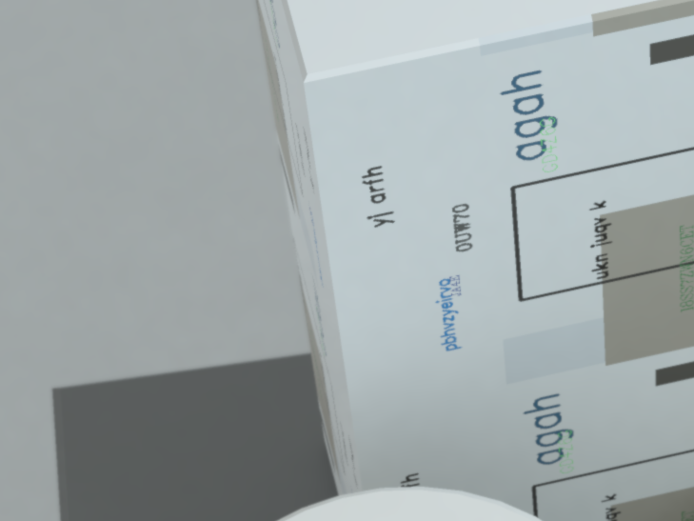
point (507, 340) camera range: 53.4 cm
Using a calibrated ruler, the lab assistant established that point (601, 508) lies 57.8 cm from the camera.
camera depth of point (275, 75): 54.8 cm
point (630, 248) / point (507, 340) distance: 2.7 cm
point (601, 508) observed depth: 57.8 cm
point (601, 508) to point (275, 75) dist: 10 cm
